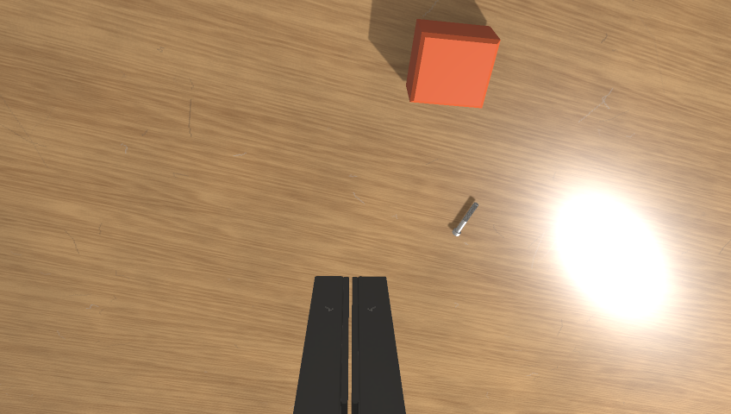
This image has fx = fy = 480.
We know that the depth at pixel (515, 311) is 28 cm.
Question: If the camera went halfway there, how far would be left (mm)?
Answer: 140

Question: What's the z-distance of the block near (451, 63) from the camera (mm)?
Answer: 170

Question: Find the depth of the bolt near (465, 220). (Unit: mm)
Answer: 234

